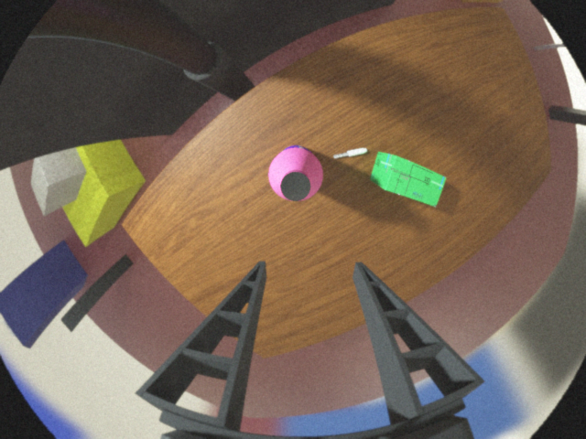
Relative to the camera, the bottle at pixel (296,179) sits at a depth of 19.2 centimetres.
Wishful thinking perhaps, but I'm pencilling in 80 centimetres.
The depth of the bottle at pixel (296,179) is 19.2 centimetres.
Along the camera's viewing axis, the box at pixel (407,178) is 30.5 centimetres out.
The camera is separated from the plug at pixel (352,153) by 36.1 centimetres.
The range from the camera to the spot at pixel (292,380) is 203.9 centimetres.
